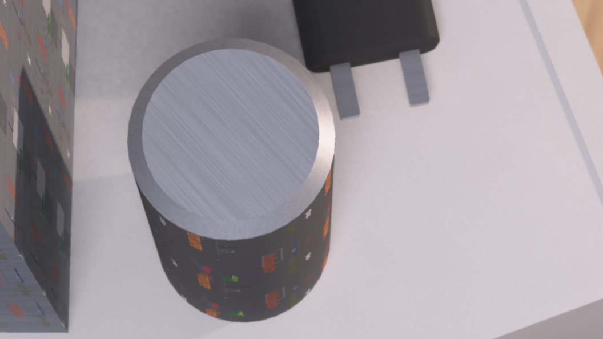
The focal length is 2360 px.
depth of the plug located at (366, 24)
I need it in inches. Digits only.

29

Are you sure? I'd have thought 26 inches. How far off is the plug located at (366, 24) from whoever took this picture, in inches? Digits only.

29

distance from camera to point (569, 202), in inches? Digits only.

29

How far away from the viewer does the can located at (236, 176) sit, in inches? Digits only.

23

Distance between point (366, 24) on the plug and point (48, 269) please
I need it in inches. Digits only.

5

